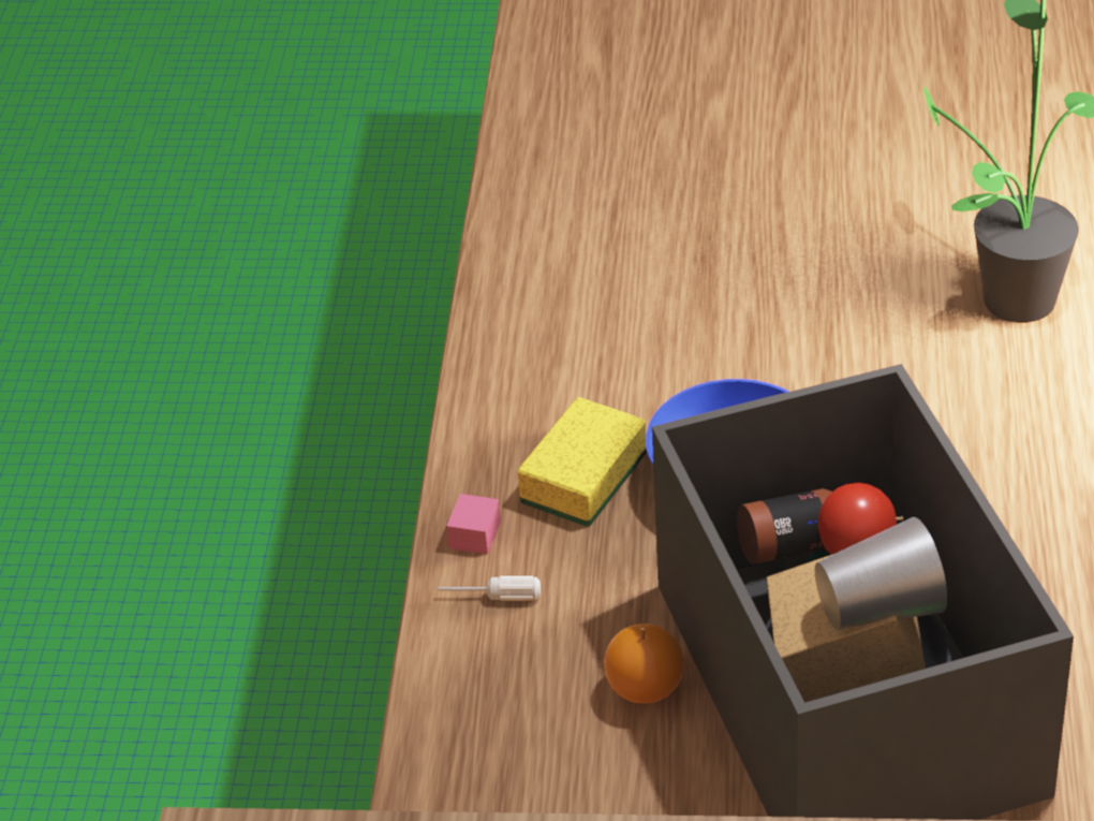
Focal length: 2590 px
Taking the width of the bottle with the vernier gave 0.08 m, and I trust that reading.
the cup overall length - 0.12 m
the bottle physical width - 0.08 m
